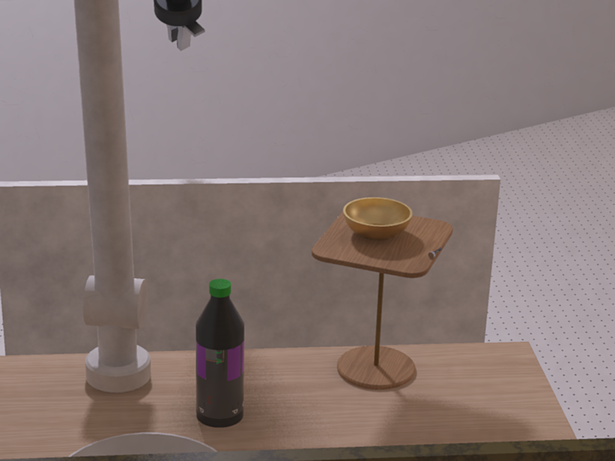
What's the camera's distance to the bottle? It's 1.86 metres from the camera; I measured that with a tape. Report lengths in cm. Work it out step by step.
Distance from the camera = 186.0 cm, as given
There's nothing to calculate: the depth is 186.0 cm.
